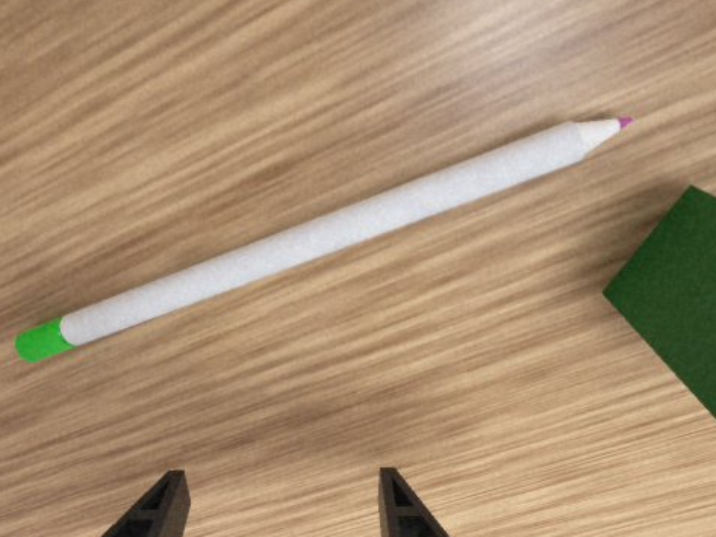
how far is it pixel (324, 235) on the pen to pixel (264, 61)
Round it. Approximately 3 centimetres.
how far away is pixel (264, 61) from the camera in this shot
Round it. Around 9 centimetres.
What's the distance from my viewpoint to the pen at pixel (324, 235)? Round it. The depth is 9 centimetres.
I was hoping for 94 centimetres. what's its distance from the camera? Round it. I'd estimate 9 centimetres.
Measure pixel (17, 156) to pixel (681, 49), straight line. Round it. Estimated: 13 centimetres.
